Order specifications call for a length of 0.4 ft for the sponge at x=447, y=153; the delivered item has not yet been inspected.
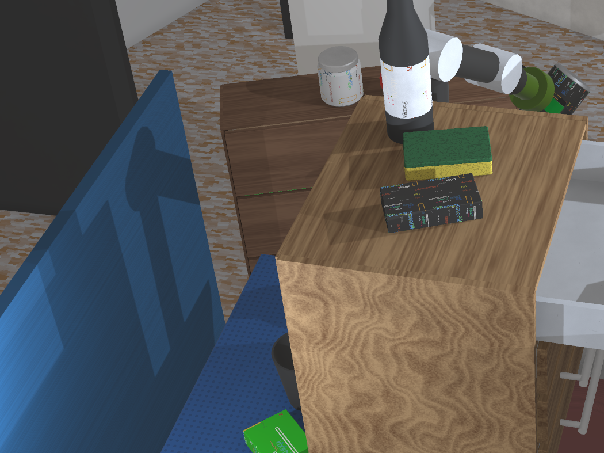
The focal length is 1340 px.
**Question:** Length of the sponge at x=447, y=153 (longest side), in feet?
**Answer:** 0.3 ft.

